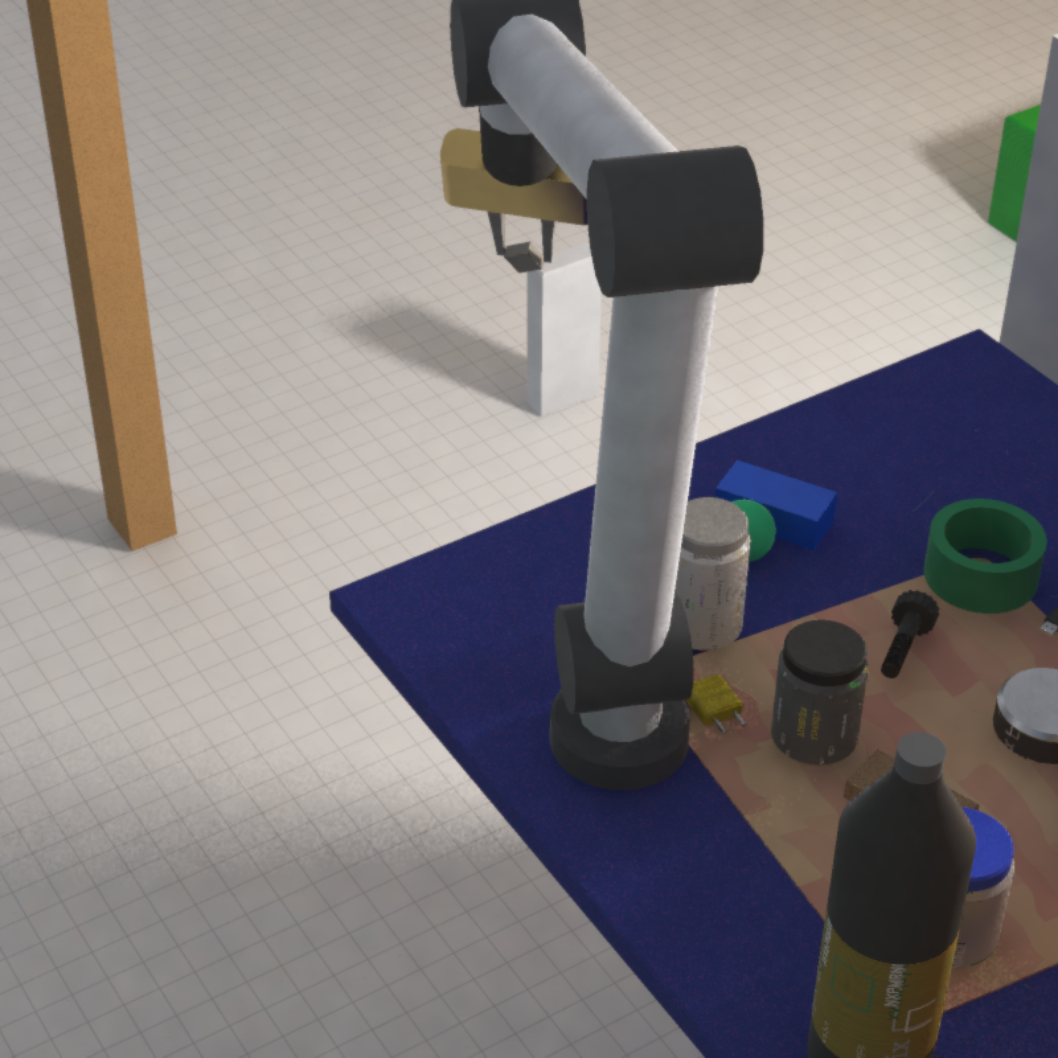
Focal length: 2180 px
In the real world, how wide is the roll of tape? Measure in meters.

0.1 m

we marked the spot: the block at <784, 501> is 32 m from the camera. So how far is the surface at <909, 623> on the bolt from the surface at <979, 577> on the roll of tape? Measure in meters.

0.08 m

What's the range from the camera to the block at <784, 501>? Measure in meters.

32 m can't be right. It looks like about 1.98 m.

